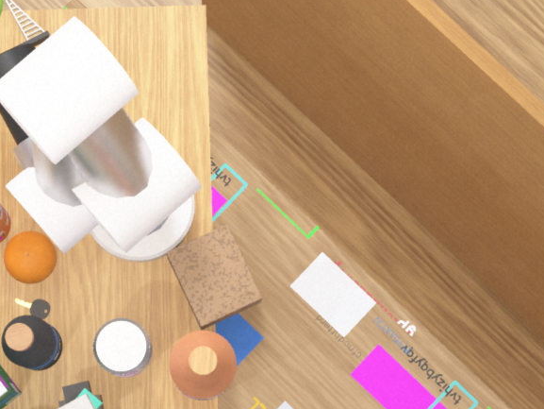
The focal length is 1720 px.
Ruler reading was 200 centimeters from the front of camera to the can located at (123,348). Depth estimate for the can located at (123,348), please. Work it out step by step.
Depth: about 200.0 cm (from the question)
Answer: 200.0 cm
